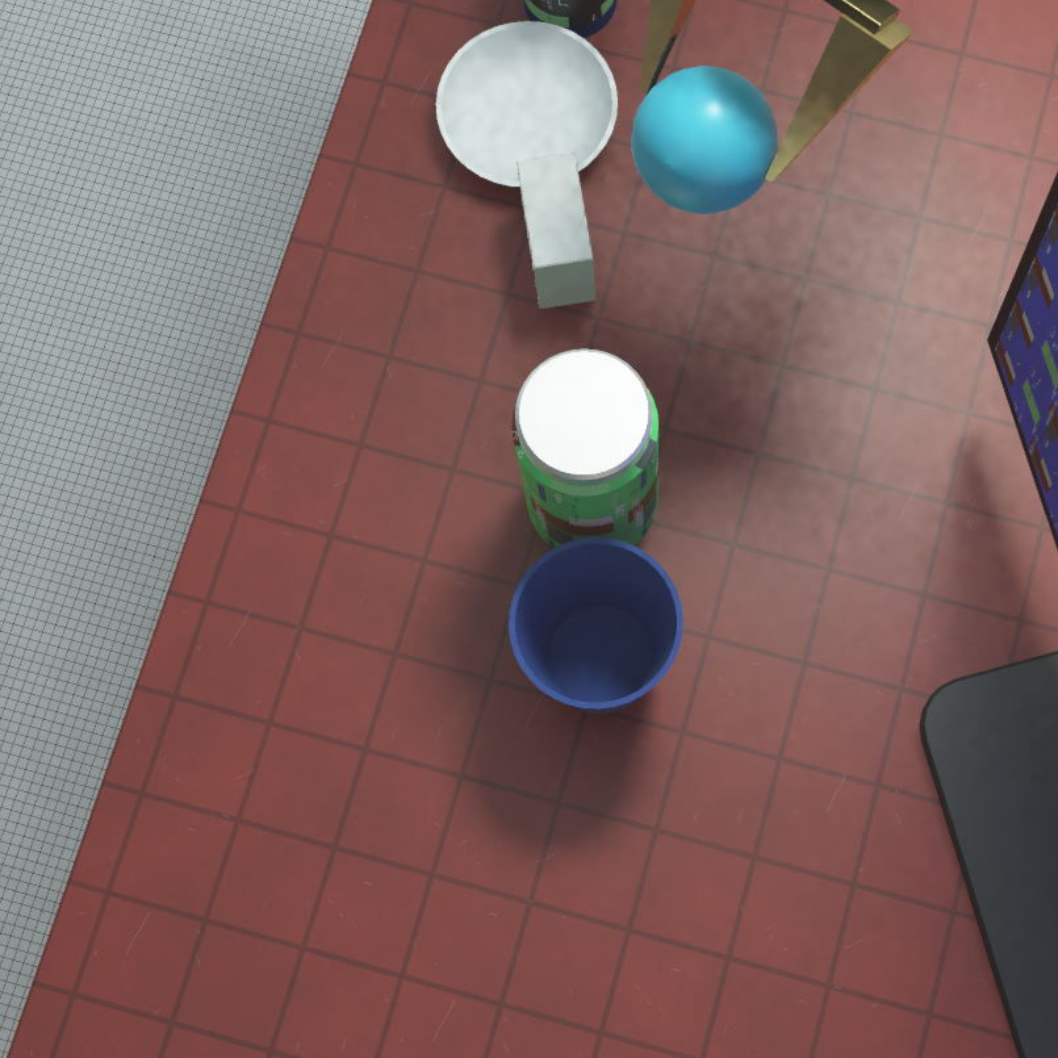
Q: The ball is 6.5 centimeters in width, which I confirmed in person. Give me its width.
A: 6.5 centimeters.
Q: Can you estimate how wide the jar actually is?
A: Roughly 6.9 centimeters.
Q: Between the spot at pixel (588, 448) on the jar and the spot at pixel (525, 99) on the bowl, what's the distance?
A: Roughly 29.7 centimeters.
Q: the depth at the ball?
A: Roughly 102.1 centimeters.
